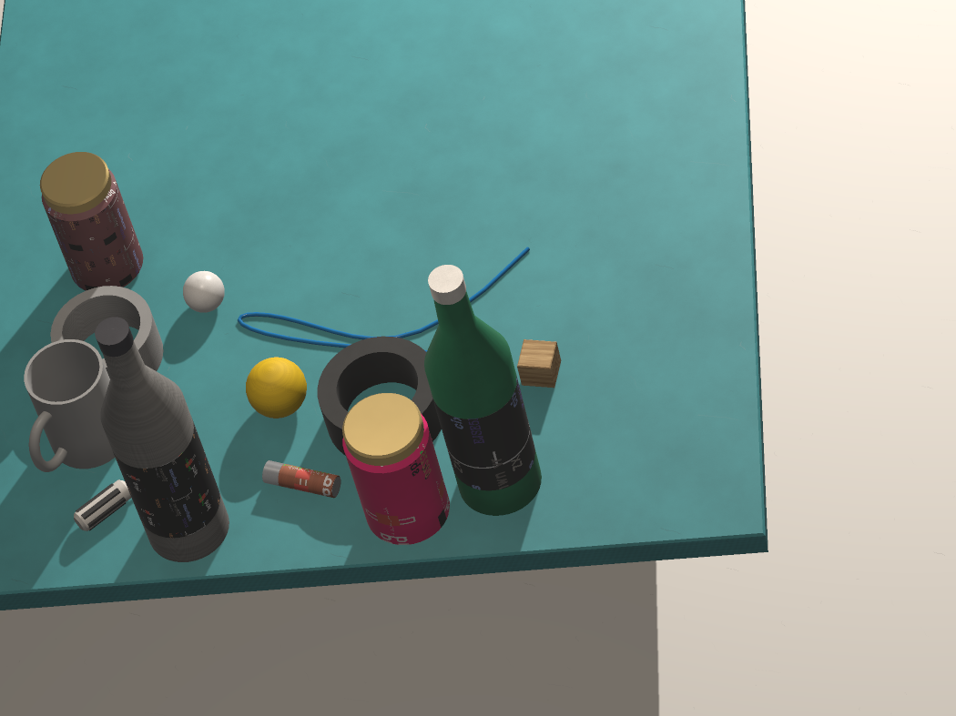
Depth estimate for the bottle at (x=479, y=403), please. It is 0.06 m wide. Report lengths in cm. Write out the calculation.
True span = 6.0 cm (as stated)
Edge pixels: (433, 401), (517, 378)
Apparent span = sqrt((517 - 433)^2 + (401 - 378)^2) = 87 px
Focal length ≈ 3750 px
Depth = focal length * true span / apparent span = 3750 * 6.0 / 87 = 258.6 cm
